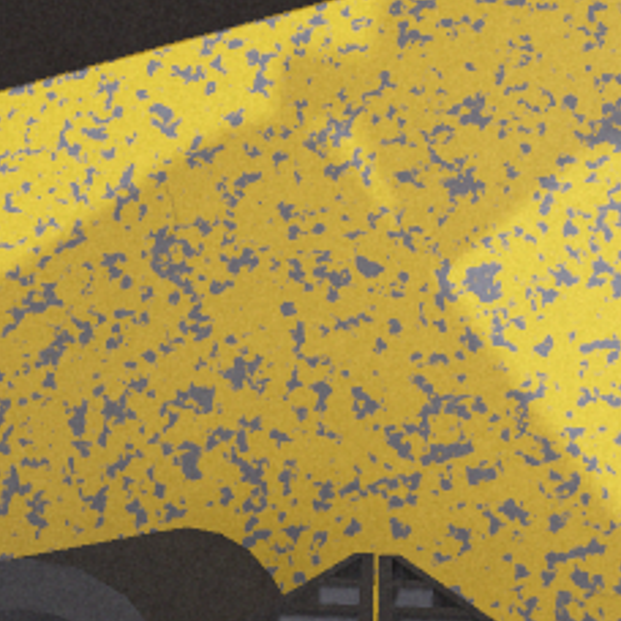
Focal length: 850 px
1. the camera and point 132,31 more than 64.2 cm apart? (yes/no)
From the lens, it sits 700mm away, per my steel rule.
yes
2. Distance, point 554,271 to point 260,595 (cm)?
about 10.1 cm
